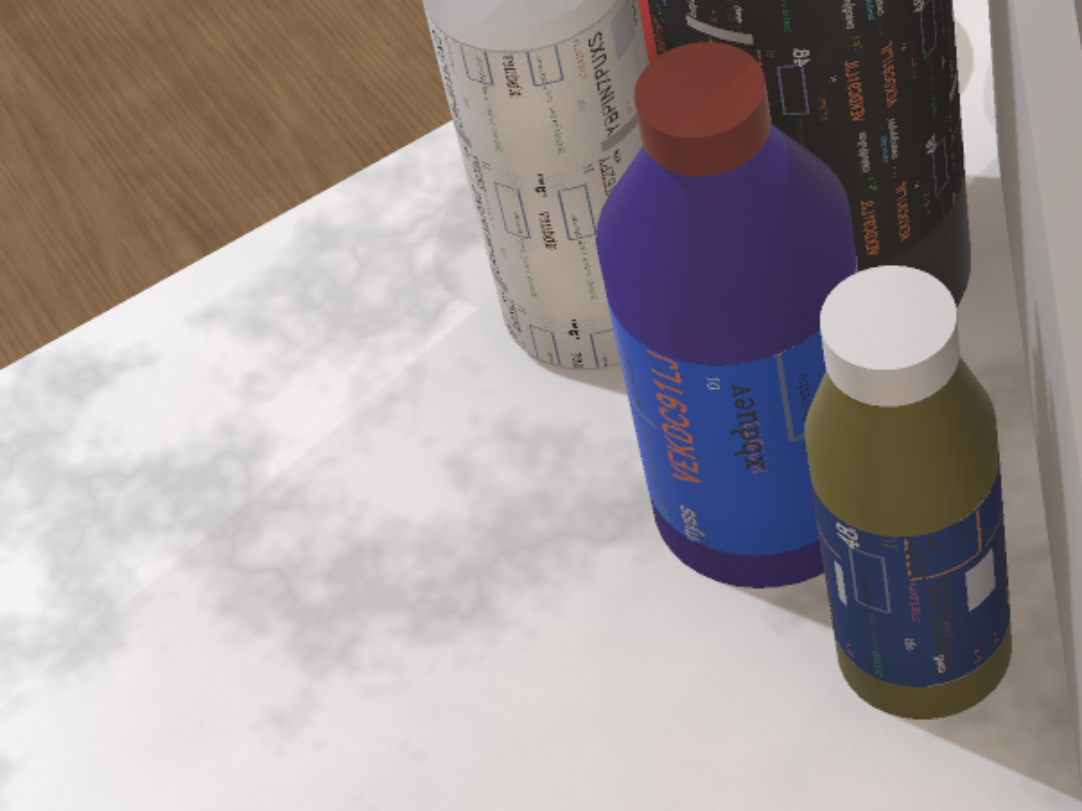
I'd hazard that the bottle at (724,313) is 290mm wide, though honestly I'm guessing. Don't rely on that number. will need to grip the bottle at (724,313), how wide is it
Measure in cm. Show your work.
Depth ≈ 74.0 cm
Opposite edges: (616, 339), (826, 297)
Span in pixels = √((826 − 616)² + (339 − 297)²) = 214 px
Focal length ≈ 3100 px
Actual span = depth × span in pixels / focal length = 74.0 × 214 / 3100 = 5.1 cm
